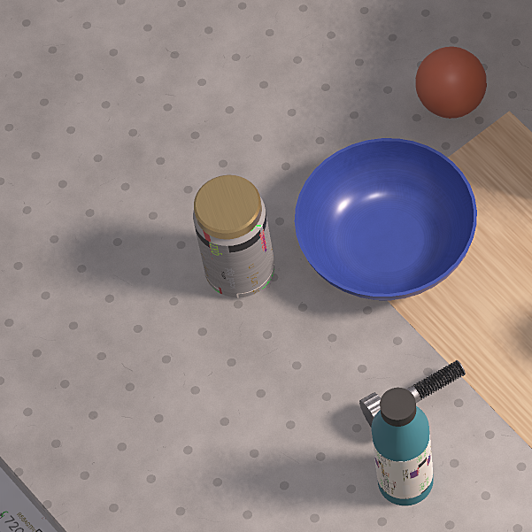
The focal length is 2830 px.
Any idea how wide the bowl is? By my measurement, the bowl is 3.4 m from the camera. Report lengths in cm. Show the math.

Depth ≈ 340.0 cm (as stated)
Edges: (295, 219), (476, 219)
Apparent size = 476 − 295 = 181 px
Real size = depth × apparent size ÷ focal length = 340.0 × 181 ÷ 2830 = 21.7 cm
